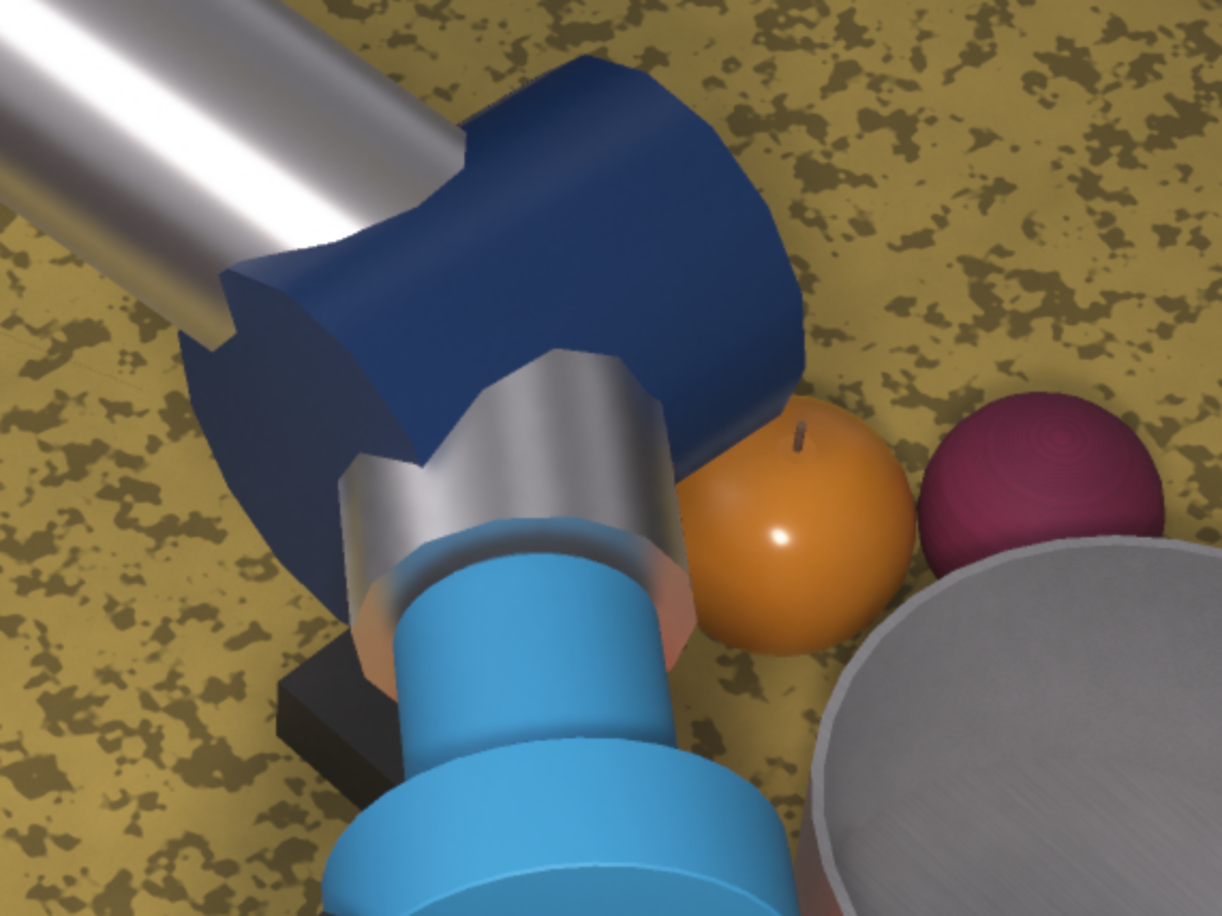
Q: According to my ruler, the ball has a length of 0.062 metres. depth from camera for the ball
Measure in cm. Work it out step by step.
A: Actual span = 6.2 cm (from the question)
Edges: (918, 497), (1148, 455)
Span in the image = √((1148 − 918)² + (497 − 455)²) = 234 px
Focal length ≈ 3990 px
Depth = focal length × actual span ÷ span in the image = 3990 × 6.2 ÷ 234 = 105.7 cm
